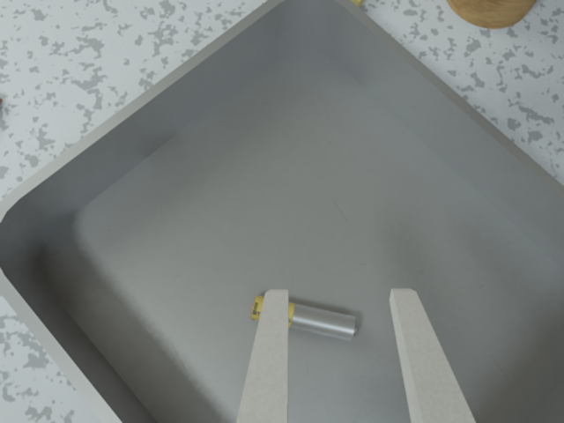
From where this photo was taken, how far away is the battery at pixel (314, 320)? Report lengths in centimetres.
19.9 centimeters.
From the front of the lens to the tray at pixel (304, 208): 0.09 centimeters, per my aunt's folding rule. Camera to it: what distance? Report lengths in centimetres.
That 0.09 centimeters doesn't fit this picture. I'd estimate 22.5 centimeters.
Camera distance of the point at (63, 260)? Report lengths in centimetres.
21.2 centimeters.
